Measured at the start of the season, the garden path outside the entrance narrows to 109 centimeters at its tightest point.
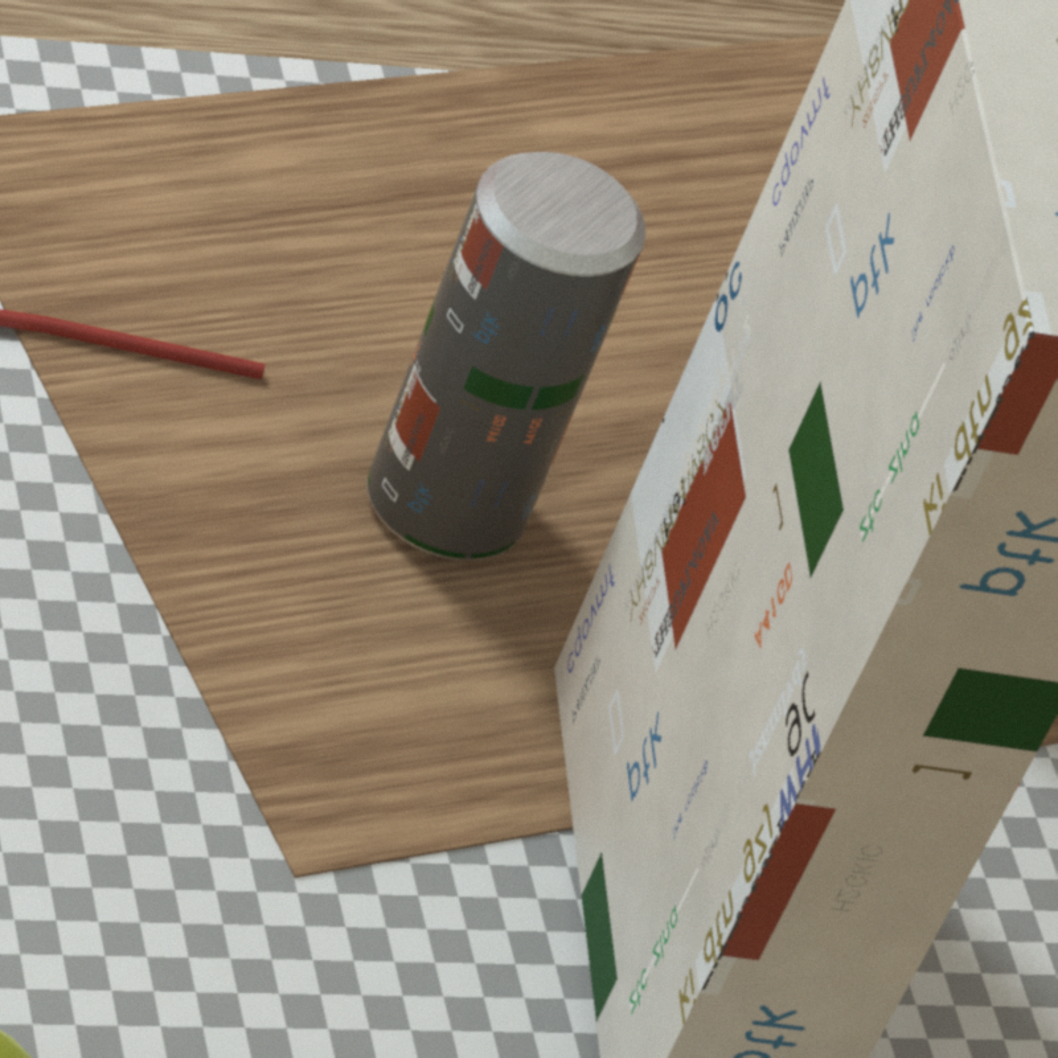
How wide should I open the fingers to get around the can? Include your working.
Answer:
Depth ≈ 147.6 cm
Endpoints: (425, 323), (583, 389)
Size in pixels = √((583 - 425)² + (389 - 323)²) = 171 px
Focal length ≈ 4820 px
Actual size = depth · size in pixels / focal length = 147.6 · 171 / 4820 = 5.2 cm
